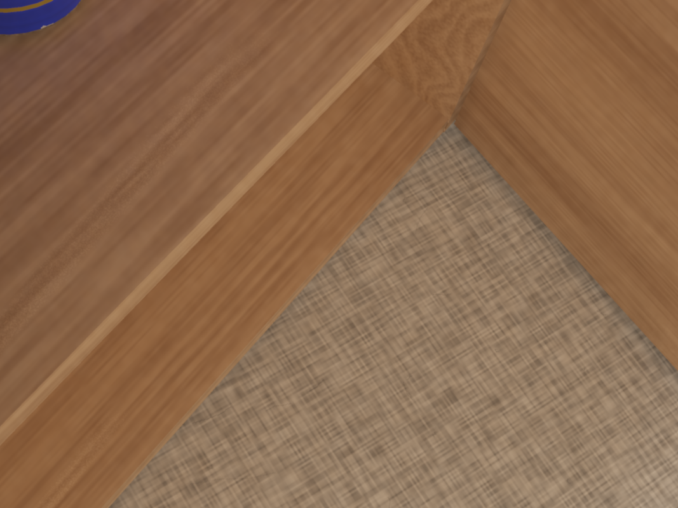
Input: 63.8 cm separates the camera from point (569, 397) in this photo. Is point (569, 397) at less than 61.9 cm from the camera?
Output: Nope.
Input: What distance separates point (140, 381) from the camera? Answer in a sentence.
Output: The camera is 58.7 cm from point (140, 381).
